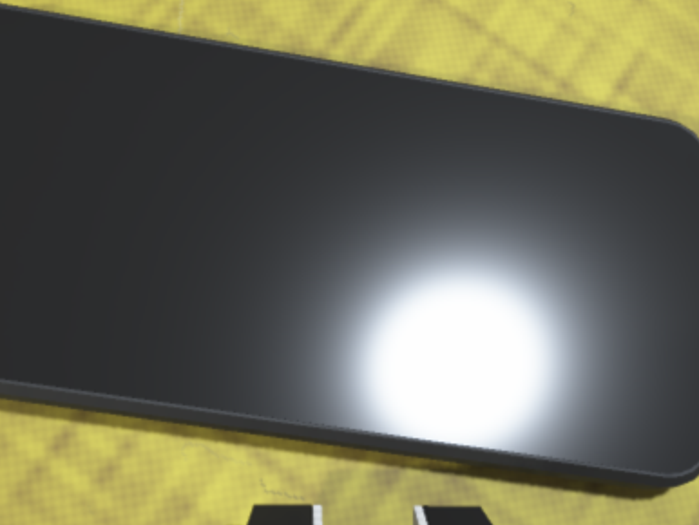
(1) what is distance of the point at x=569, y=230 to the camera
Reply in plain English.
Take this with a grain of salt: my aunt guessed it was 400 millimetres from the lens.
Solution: The point at x=569, y=230 sits about 164 millimetres away.
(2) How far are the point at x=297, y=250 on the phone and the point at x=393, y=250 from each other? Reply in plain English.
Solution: They're about 16 millimetres apart.
